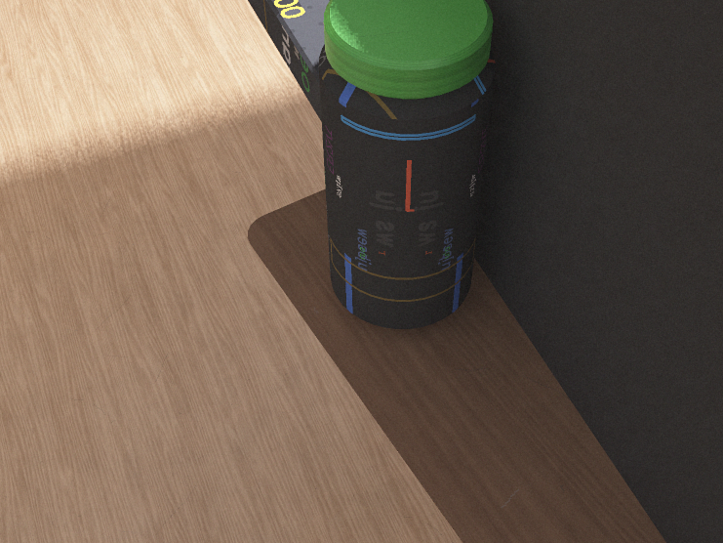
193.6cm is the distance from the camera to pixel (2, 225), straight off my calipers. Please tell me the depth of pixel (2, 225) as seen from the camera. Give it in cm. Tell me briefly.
193.6cm from the camera.
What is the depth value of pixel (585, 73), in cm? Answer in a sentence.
The camera is 34.1cm from pixel (585, 73).
